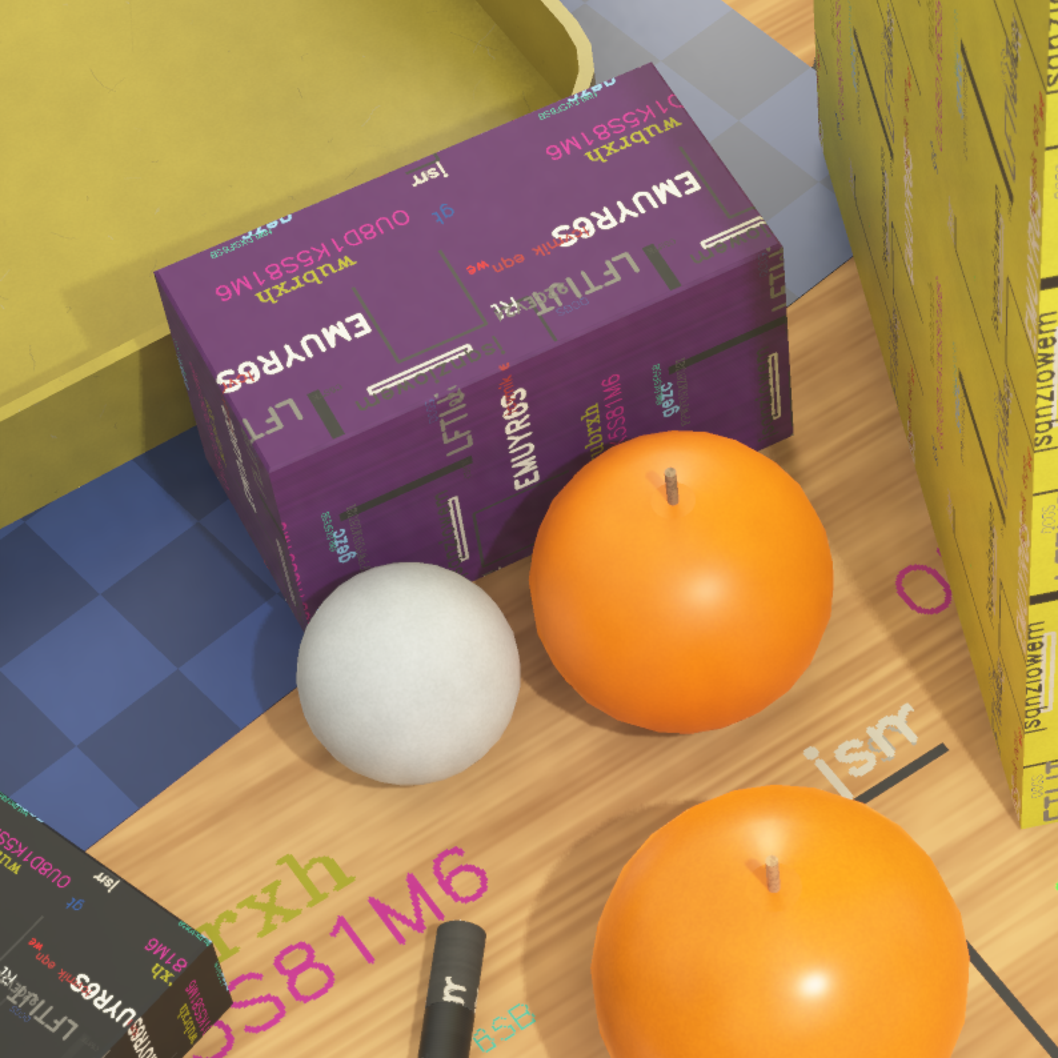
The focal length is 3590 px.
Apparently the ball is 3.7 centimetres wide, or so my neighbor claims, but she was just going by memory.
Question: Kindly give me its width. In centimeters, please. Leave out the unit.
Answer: 4.7

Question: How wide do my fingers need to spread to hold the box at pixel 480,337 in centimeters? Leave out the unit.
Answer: 8

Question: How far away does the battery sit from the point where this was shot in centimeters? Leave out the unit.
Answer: 73.9

